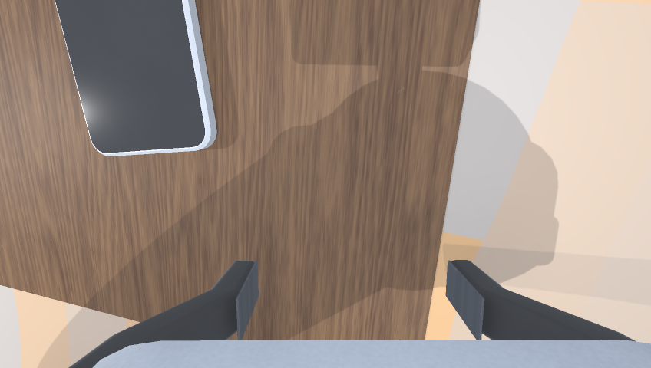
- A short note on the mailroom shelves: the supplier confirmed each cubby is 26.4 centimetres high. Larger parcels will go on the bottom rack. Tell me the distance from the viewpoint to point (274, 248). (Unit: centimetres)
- approx. 17.8 cm
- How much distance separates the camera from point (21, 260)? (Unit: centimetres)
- approx. 23.3 cm
